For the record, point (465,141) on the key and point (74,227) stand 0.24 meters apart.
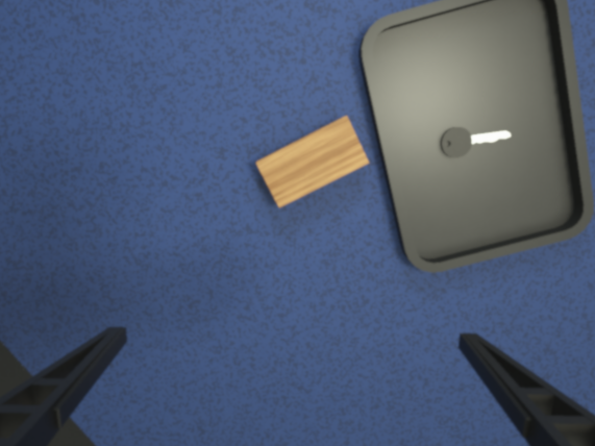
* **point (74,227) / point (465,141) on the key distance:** 0.24 meters
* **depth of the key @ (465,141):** 0.245 meters
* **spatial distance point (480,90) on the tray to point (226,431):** 0.271 meters
